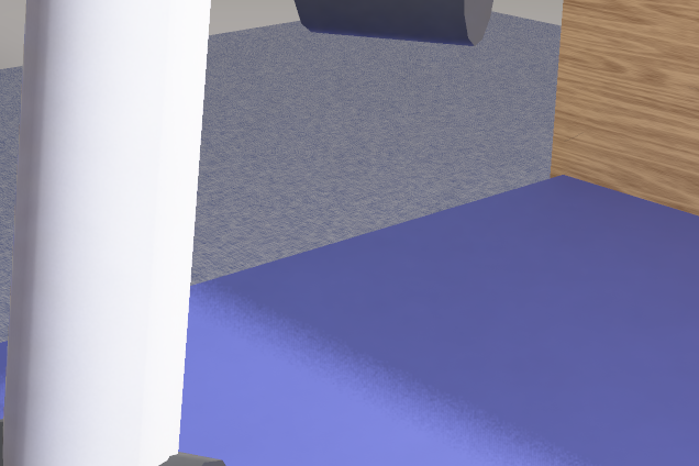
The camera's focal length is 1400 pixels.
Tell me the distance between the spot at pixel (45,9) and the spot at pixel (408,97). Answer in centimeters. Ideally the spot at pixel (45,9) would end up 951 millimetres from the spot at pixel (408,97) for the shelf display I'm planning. Approx. 459.7 centimetres.
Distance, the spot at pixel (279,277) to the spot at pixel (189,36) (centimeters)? Approx. 53.6 centimetres.
